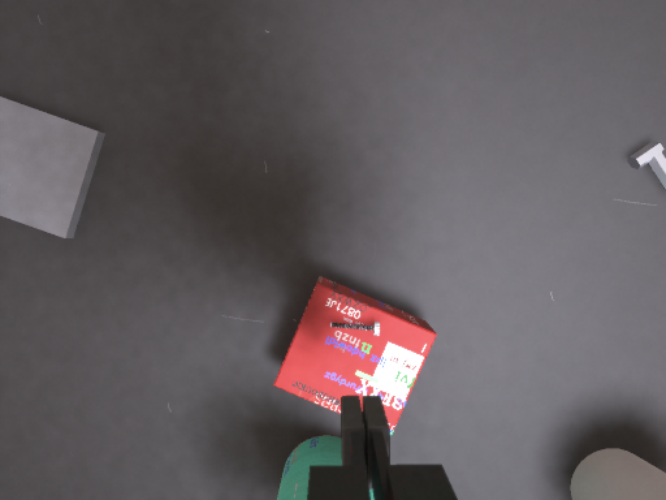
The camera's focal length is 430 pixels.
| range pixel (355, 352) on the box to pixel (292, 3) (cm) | 19.9 |
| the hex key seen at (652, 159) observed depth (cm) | 24.2 |
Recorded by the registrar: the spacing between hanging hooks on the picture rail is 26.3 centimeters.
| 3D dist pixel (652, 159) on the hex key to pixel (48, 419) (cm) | 38.9 |
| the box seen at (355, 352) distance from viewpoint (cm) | 22.7 |
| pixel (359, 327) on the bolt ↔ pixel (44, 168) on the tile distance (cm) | 20.1 |
